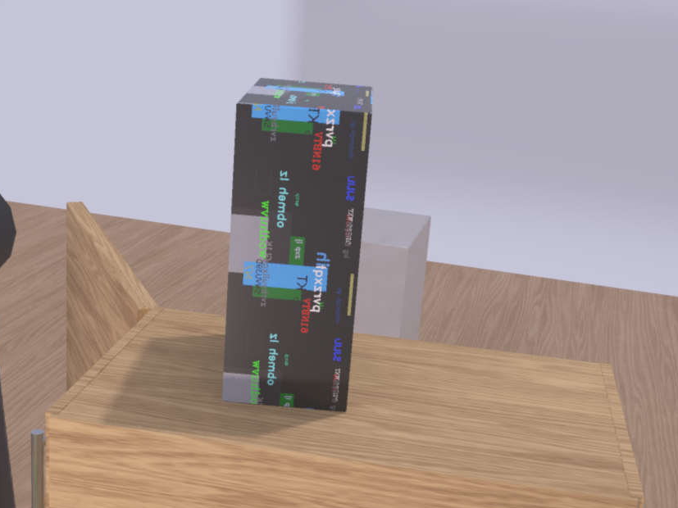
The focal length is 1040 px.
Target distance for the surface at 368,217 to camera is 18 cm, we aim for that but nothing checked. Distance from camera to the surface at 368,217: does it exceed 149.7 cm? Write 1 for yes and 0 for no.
1

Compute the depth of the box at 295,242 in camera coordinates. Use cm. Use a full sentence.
The box at 295,242 is at a depth of 51 cm.

